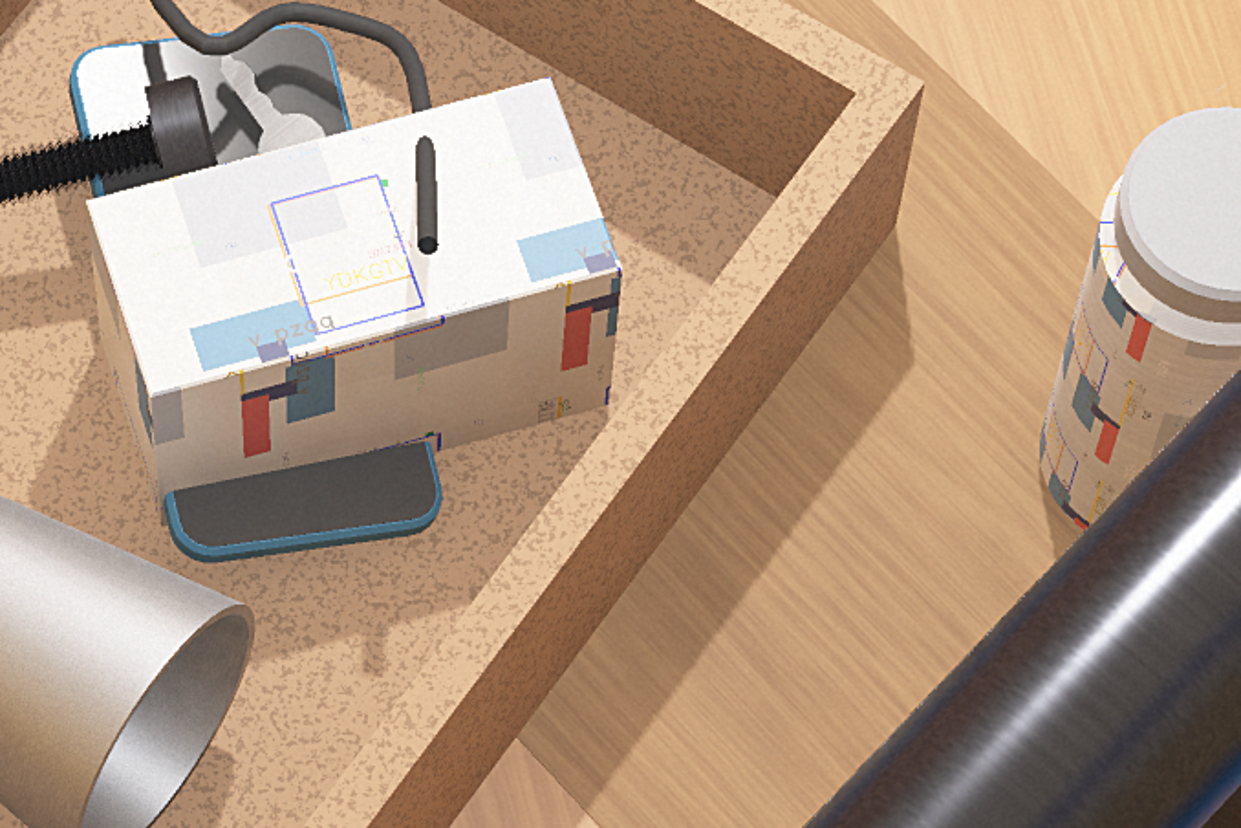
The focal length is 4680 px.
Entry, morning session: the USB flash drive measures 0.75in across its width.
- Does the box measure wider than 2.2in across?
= Yes
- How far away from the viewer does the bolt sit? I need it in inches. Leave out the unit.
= 51
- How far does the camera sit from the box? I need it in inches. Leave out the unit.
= 48.7
